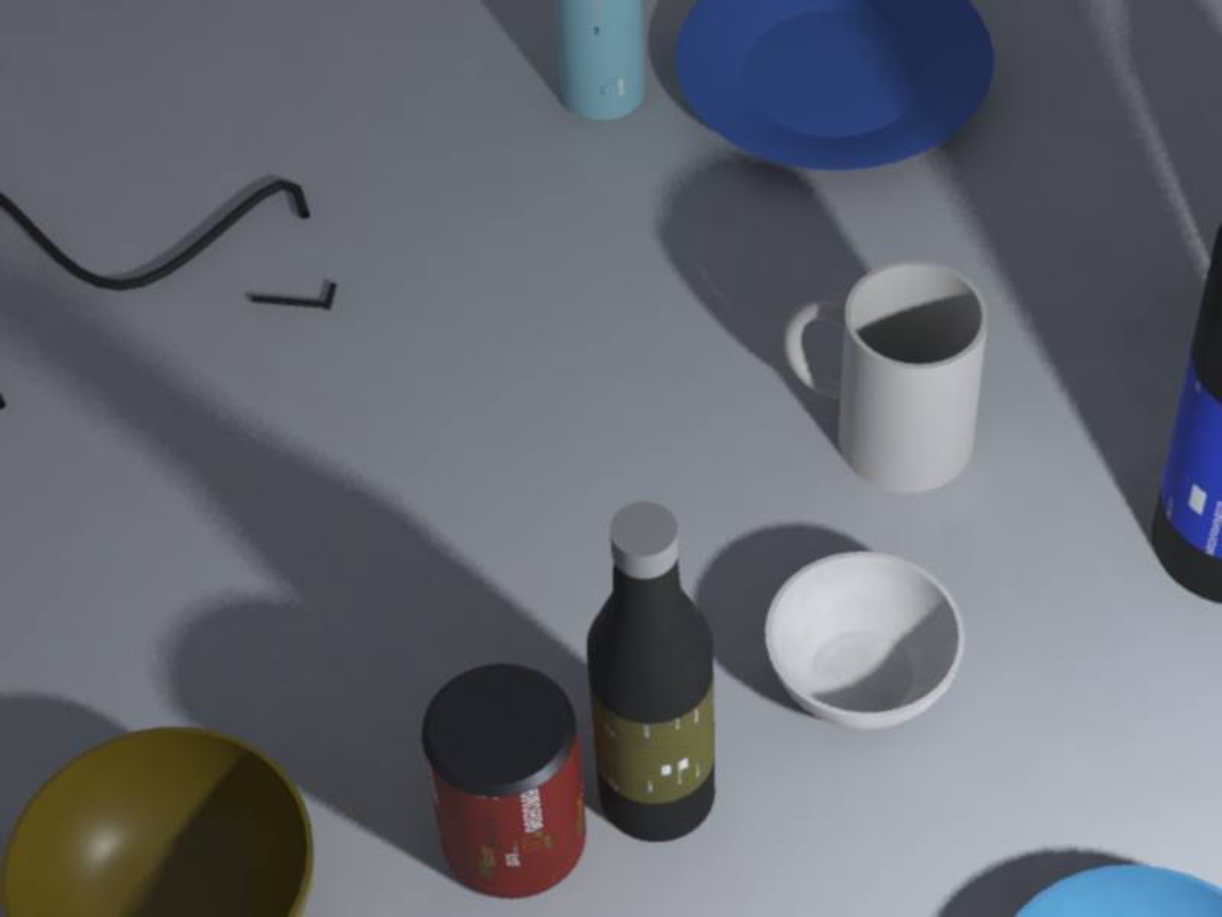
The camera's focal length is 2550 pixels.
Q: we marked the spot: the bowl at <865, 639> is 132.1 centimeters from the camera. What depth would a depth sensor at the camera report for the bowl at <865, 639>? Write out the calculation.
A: Distance from the camera: about 132.1 cm (from the question)
No estimate is needed, so the answer is 132.1 cm.
